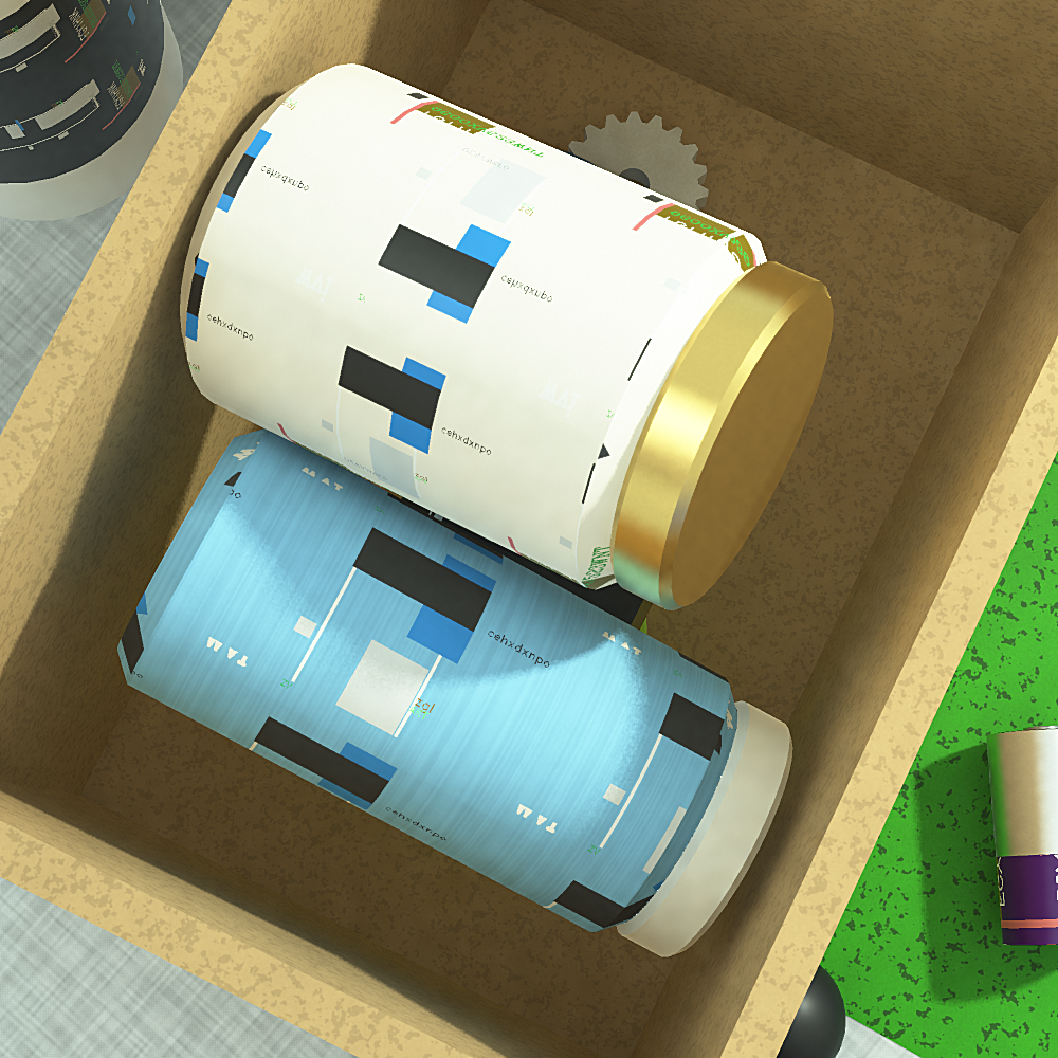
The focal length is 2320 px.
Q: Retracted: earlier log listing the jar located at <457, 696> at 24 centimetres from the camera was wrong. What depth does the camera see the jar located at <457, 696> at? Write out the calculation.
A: Physical size ≈ 14.9 cm
Edge pixels: (171, 541), (755, 854)
Apparent size = √((755 - 171)² + (854 - 541)²) = 663 px
Depth = focal length · physical size / apparent size = 2320 · 14.9 / 663 = 52.1 cm
